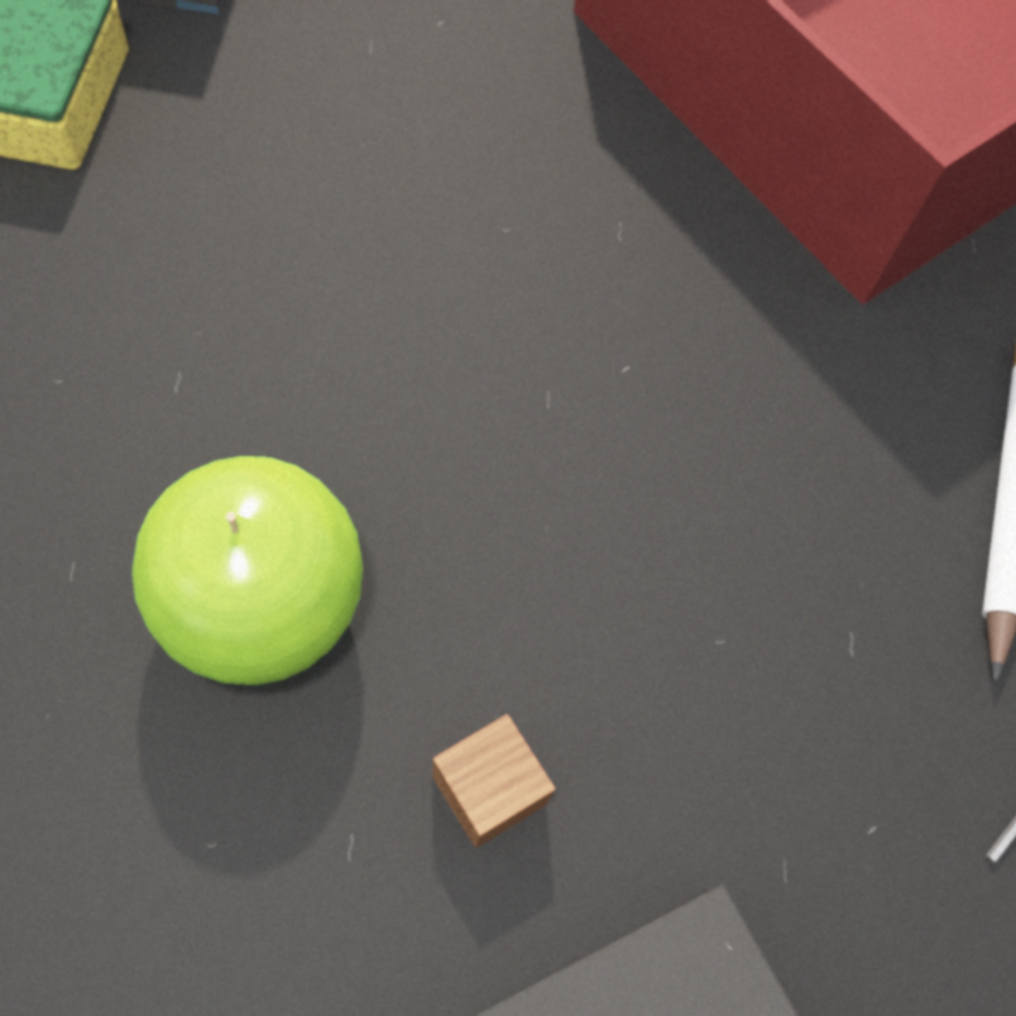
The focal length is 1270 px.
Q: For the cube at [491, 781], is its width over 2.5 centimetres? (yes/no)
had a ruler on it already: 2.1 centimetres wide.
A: No
